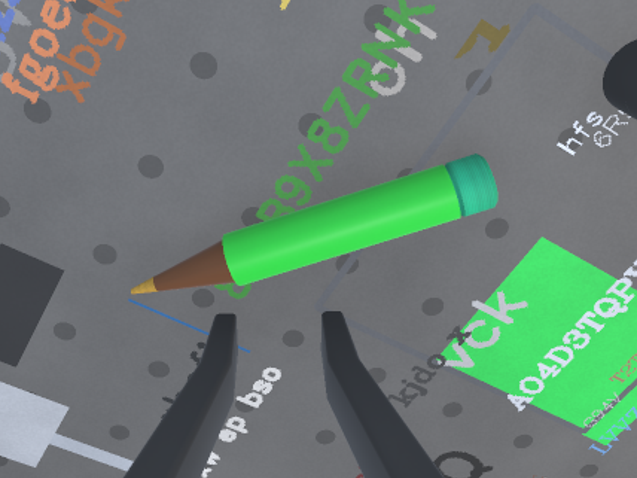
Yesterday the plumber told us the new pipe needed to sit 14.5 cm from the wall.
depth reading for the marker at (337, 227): 13.5 cm
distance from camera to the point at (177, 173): 13.9 cm
